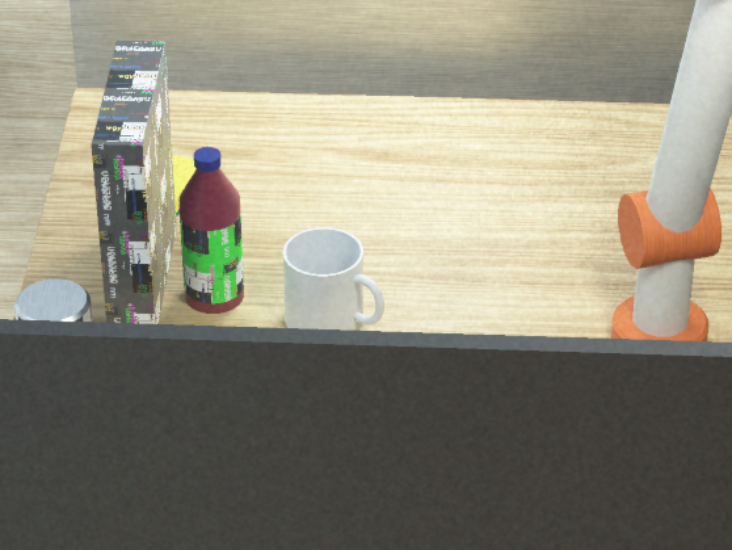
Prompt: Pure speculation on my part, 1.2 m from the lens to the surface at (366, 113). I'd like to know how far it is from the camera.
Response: Approximately 3.09 m.

